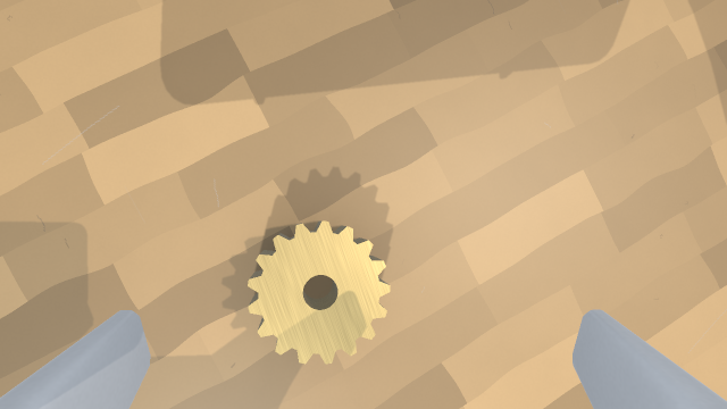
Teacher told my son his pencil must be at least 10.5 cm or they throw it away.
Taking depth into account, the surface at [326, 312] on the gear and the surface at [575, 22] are 15.2 cm apart.
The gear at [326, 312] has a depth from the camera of 13.5 cm.
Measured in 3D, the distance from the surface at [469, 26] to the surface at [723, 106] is 11.8 cm.
